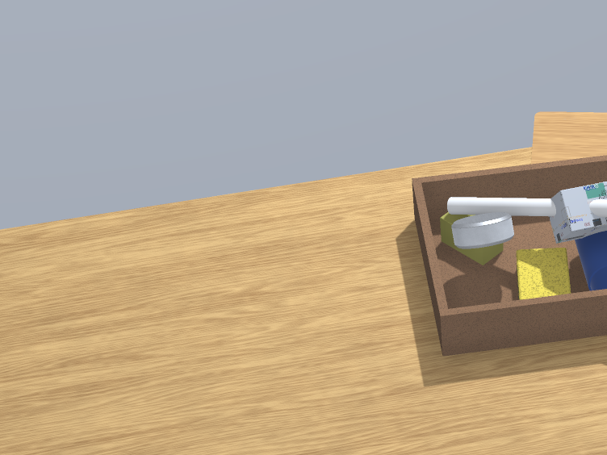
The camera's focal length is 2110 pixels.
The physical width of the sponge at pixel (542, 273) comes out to 0.07 m.
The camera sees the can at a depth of 2.92 m.
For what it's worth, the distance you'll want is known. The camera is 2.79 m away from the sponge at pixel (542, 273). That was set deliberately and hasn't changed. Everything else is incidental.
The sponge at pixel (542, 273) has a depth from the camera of 2.79 m.
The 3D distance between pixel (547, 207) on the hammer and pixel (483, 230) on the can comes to 0.1 m.
